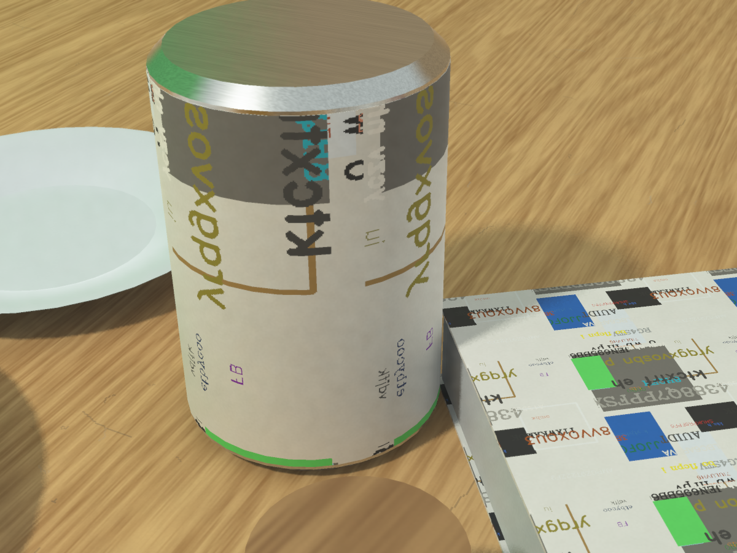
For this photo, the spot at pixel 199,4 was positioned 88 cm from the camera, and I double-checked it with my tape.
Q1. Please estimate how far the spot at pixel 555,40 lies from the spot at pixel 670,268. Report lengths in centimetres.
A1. 32.8 cm

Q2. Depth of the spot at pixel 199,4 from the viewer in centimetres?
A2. 88 cm

